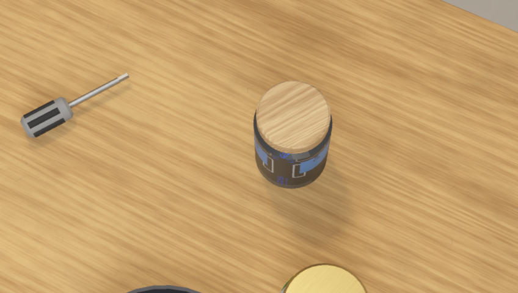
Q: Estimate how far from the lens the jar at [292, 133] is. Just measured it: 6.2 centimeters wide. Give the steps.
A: True span ≈ 6.2 cm (as stated)
Edges: (254, 134), (330, 134)
Span in the image = 330 − 254 = 76 px
Focal length ≈ 850 px
Distance = focal length × true span / span in the image = 850 × 6.2 / 76 = 69.3 cm
